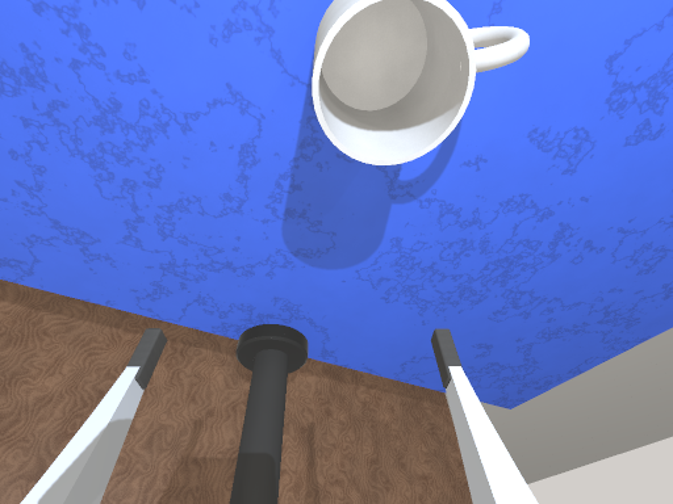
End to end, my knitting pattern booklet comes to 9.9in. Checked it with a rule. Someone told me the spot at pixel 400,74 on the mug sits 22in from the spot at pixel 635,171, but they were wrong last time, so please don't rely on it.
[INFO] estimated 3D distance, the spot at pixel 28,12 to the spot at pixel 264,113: 5.6in
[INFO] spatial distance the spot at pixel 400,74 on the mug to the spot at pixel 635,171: 8.8in
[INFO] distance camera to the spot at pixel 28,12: 7.6in
